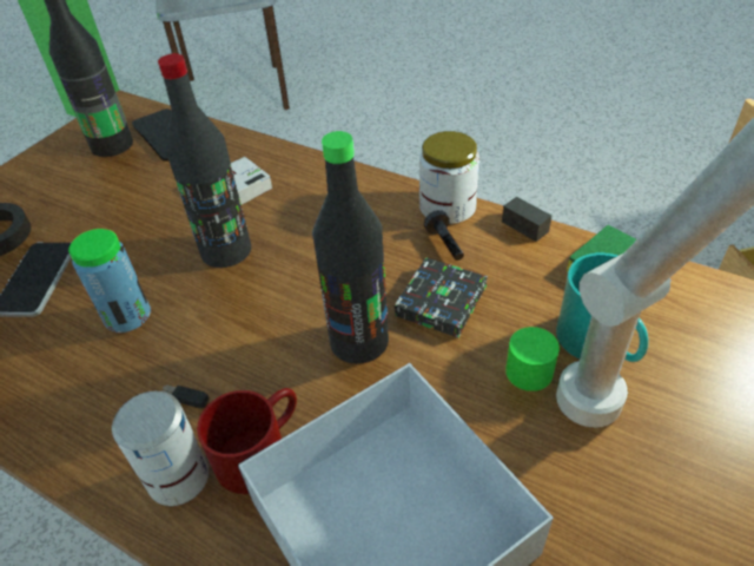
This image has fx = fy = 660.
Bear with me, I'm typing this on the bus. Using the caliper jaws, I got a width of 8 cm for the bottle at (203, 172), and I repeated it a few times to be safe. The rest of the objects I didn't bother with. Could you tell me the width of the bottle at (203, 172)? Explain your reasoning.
Actual size ≈ 8.0 cm (given)
Answer: 8.0 cm
